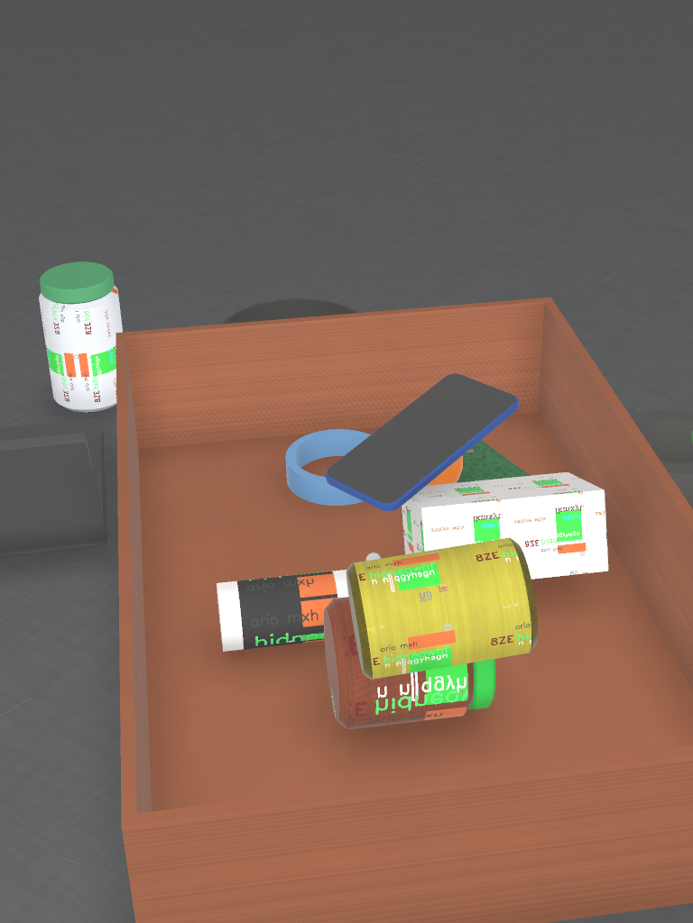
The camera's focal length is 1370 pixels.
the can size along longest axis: 4.4 inches
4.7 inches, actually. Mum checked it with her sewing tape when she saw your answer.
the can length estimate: 4.7 inches
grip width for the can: 3 inches
